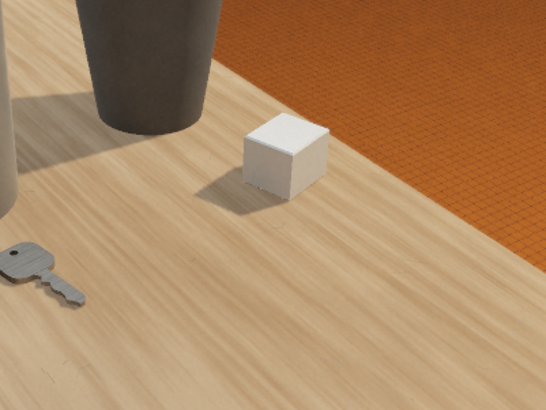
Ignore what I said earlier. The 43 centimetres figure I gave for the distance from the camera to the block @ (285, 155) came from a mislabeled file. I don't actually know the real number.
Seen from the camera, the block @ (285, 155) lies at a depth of 51 centimetres.
